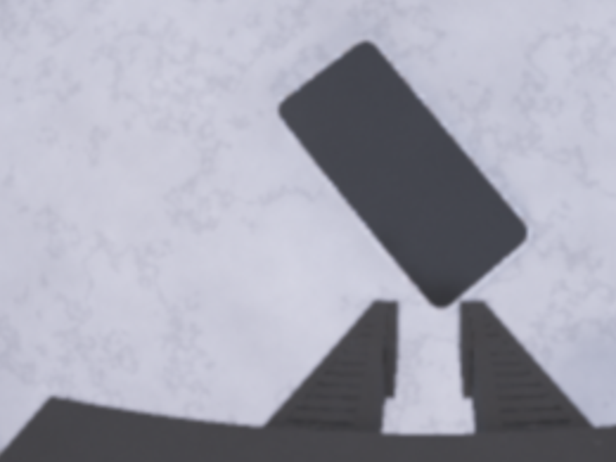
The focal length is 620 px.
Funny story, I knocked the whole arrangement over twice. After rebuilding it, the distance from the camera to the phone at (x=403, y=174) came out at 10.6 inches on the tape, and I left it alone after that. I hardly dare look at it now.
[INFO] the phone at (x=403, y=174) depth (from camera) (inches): 10.6
